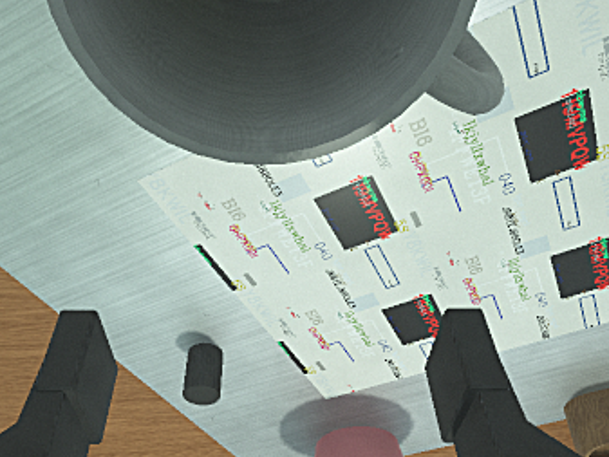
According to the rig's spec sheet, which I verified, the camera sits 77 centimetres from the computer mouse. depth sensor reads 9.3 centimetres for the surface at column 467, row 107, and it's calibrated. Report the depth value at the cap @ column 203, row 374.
That's 22.1 centimetres.
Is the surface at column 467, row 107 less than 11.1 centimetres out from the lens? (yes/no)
Yes
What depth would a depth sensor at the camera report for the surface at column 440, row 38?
It's 7.6 centimetres away.
